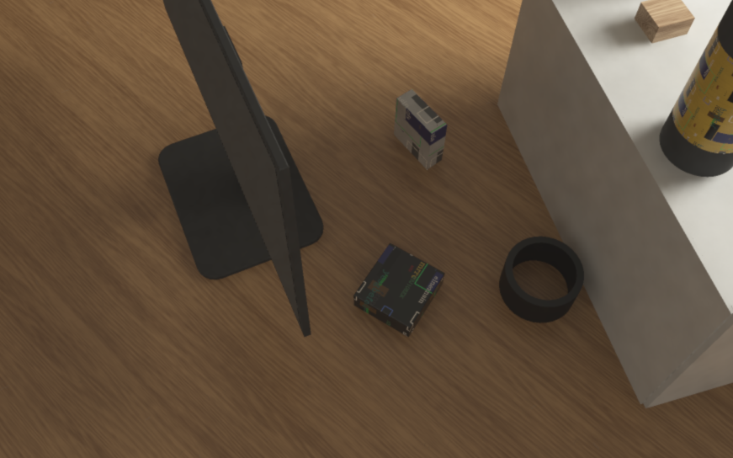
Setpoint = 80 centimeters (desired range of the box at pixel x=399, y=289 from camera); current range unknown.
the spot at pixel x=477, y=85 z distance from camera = 115.7 centimeters
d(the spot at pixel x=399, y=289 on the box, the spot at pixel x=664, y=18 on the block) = 42.1 centimeters
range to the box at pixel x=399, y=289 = 96.4 centimeters
